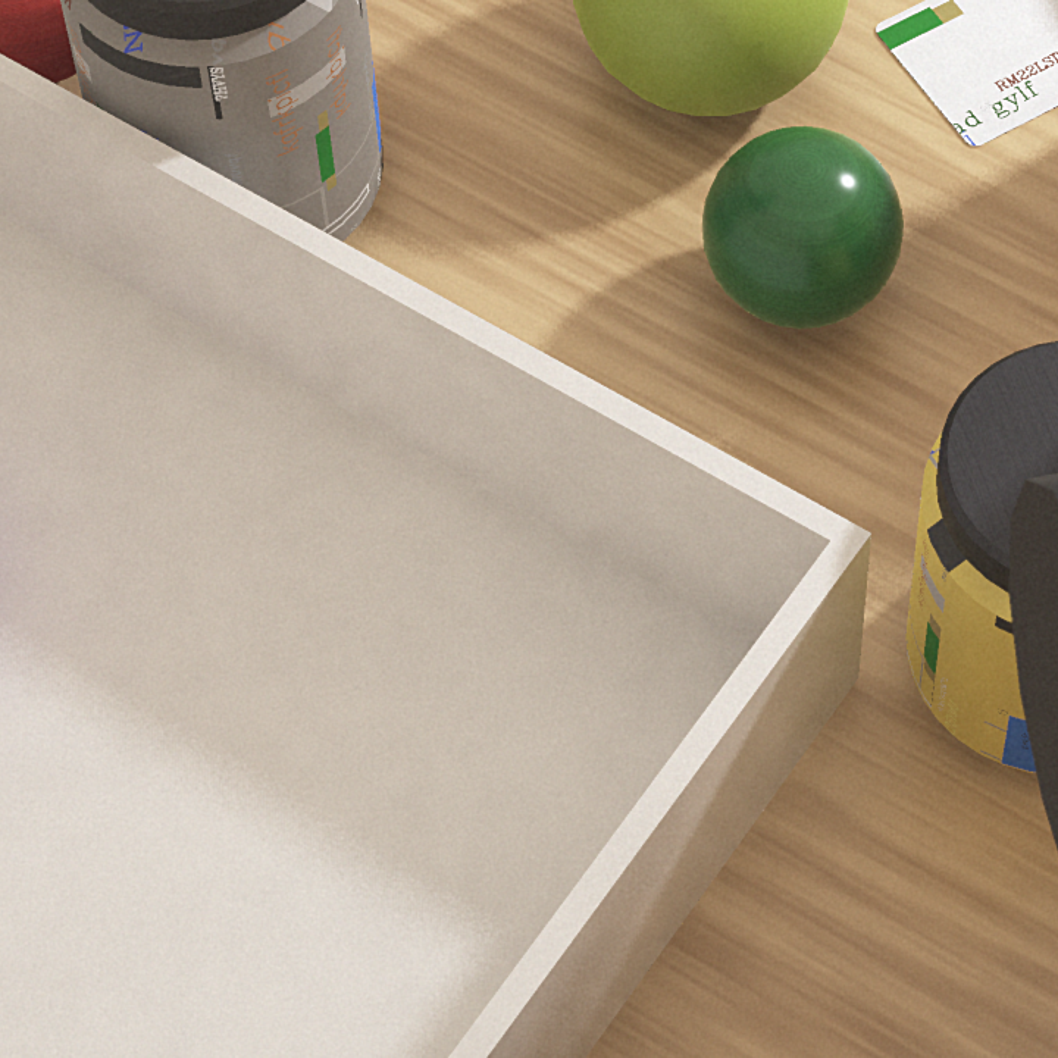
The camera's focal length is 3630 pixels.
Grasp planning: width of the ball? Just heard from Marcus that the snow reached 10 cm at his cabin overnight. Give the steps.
Distance from the camera ≈ 100.9 cm
Edges: (703, 227), (902, 227)
Apparent span = 902 - 703 = 199 px
Physical span = distance from the camera × apparent span / focal length = 100.9 × 199 / 3630 = 5.5 cm
